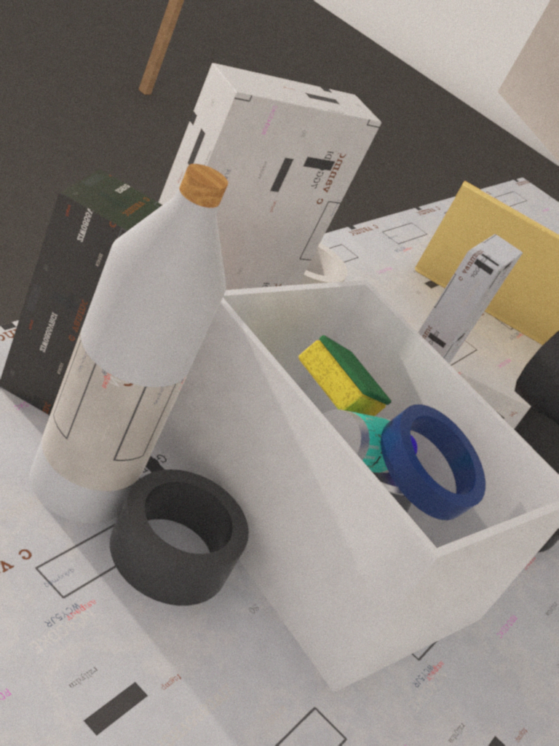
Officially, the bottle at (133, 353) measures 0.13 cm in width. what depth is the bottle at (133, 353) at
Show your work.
0.13 cm can't be right, so I'll go by the picture.
True size ≈ 8.6 cm
Endpoints: (83, 322), (192, 362)
Size in the image = √((192 - 83)² + (362 - 322)²) = 116 px
Focal length ≈ 940 px
Depth = focal length × true size / size in the image = 940 × 8.6 / 116 = 69.7 cm
